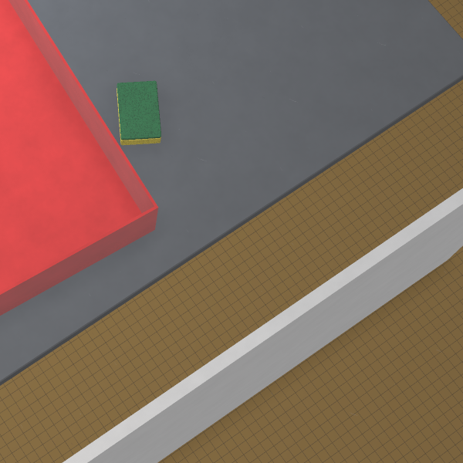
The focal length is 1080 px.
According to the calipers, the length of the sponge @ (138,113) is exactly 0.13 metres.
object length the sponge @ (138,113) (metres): 0.13
